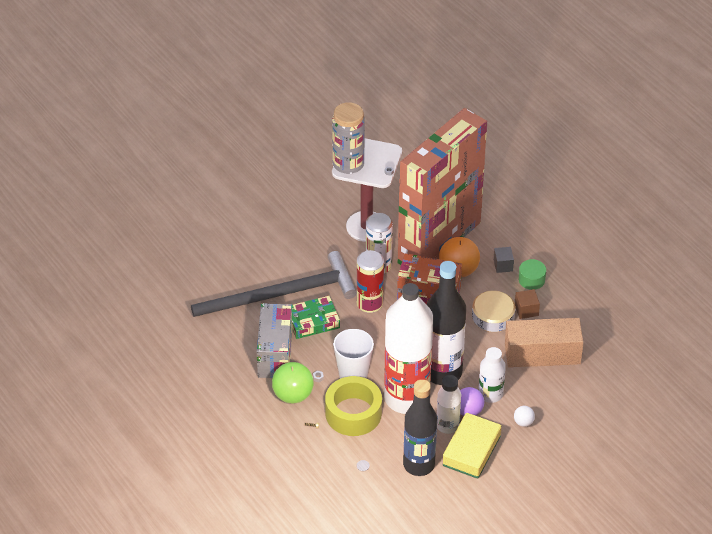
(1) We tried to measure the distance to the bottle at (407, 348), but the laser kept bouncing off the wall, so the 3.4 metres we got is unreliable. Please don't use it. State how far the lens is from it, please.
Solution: 4.24 metres
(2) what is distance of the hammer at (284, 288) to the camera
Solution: 4.57 metres
